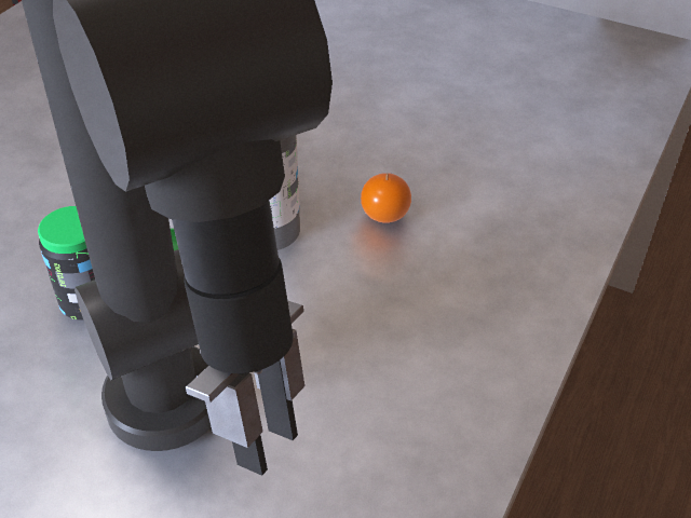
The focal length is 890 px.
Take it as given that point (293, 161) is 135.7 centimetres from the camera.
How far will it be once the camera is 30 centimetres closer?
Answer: 105.7 centimetres
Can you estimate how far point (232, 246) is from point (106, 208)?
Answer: 35.6 centimetres
